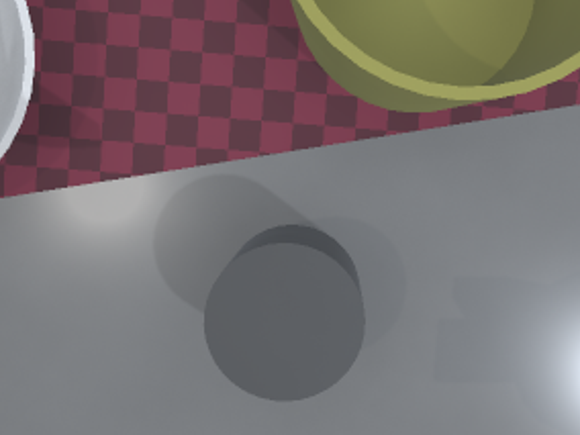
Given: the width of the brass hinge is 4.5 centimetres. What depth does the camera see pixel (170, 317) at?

27.8 centimetres

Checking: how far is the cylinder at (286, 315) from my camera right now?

23 centimetres

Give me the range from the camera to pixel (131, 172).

27.3 centimetres

